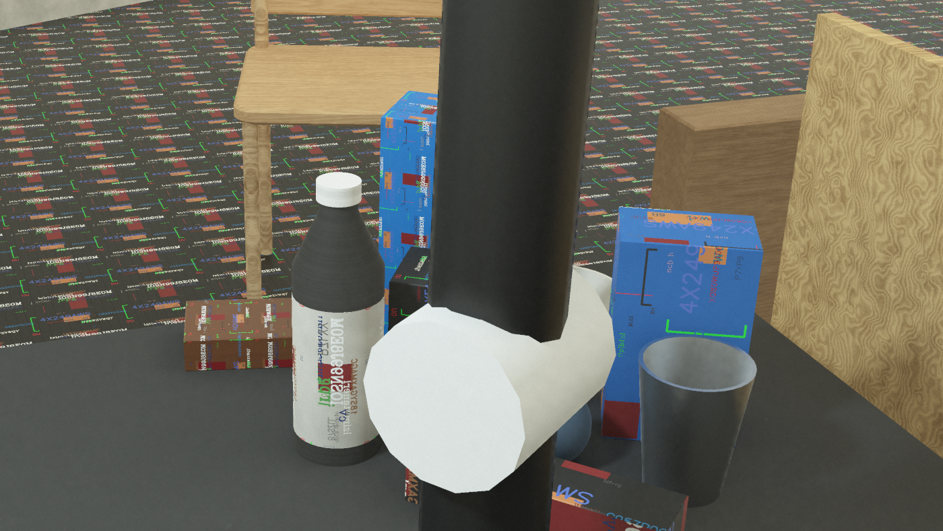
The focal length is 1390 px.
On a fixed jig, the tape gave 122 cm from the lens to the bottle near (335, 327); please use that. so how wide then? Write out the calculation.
Depth ≈ 122.0 cm (from the question)
Endpoints: (292, 319), (383, 319)
Span in pixels = 383 - 292 = 91 px
True span = depth * span in pixels / focal length = 122.0 * 91 / 1390 = 8.0 cm
